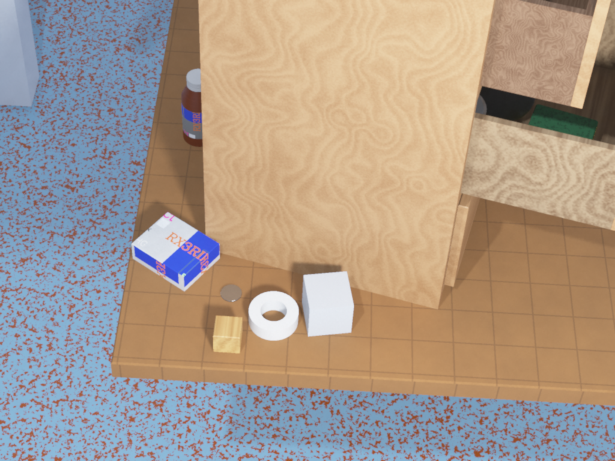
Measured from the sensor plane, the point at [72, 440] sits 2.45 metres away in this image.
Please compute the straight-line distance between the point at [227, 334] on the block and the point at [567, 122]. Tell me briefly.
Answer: Straight line: 0.46 metres.
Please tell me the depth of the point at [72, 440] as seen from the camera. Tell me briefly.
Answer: 2.45 metres.
